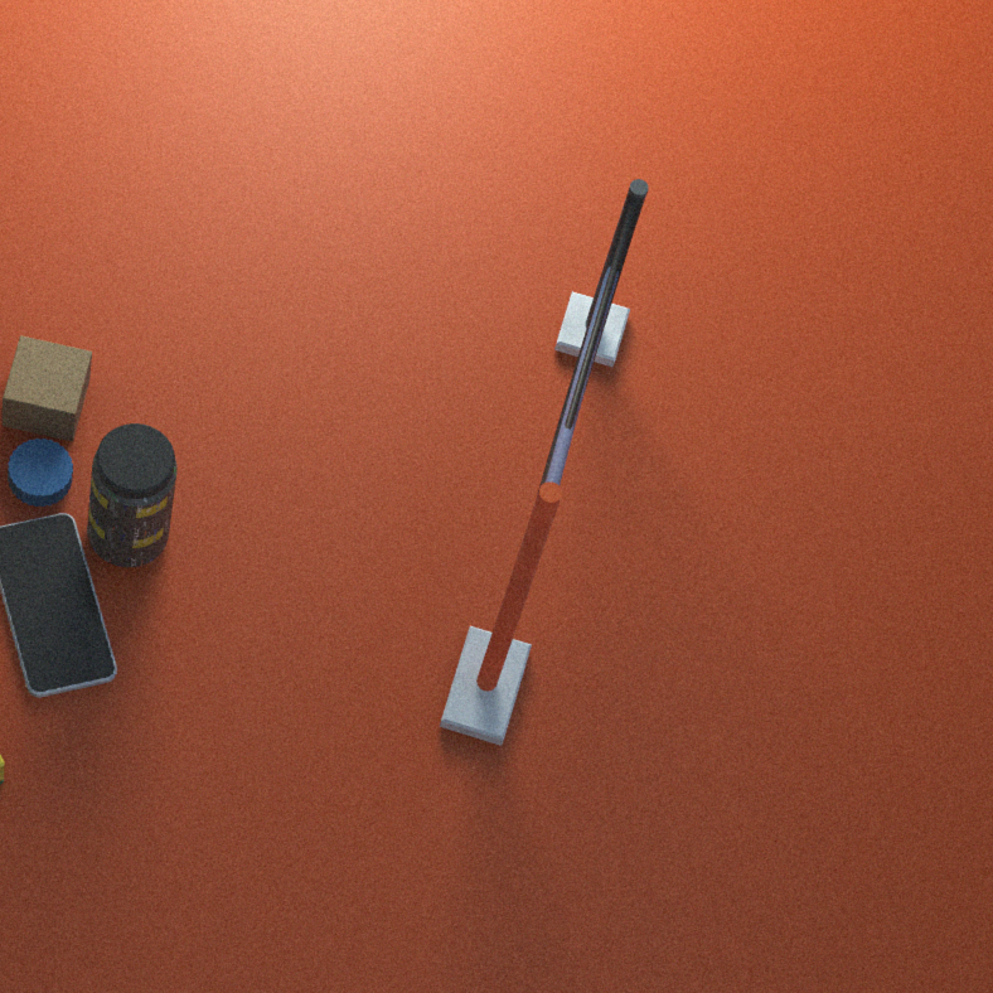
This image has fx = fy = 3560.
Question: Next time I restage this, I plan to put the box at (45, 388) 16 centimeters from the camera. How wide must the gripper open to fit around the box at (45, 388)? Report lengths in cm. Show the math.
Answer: Distance ≈ 300.4 cm
Endpoints: (8, 379), (84, 397)
Span in pixels = √((84 − 8)² + (397 − 379)²) = 78 px
Physical span = distance × span in pixels / focal length = 300.4 × 78 / 3560 = 6.6 cm
